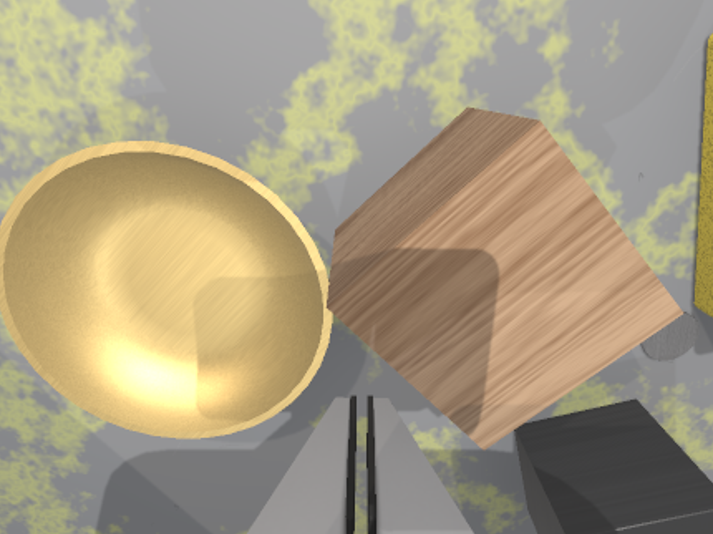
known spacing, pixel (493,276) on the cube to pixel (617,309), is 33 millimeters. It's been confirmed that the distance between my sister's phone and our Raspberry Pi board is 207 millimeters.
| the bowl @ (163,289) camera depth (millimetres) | 169 |
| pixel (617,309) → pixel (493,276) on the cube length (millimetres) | 33 |
